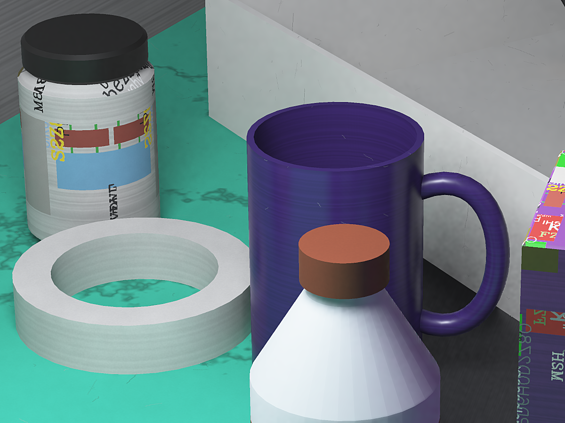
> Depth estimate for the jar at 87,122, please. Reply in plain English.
Estimated at 110.5cm.
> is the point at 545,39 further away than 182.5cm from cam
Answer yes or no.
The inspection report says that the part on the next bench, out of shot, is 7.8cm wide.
No
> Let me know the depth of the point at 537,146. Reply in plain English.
The point at 537,146 sits about 124.1cm away.
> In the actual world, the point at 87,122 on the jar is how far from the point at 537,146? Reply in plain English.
Approximately 26.3cm.
